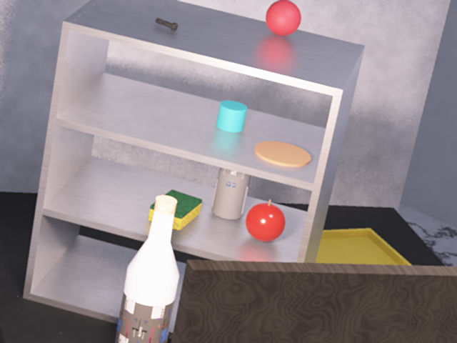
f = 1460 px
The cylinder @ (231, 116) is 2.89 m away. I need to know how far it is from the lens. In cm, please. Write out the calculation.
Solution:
Distance = 289.0 cm (your figure)
So the depth is 289.0 cm.
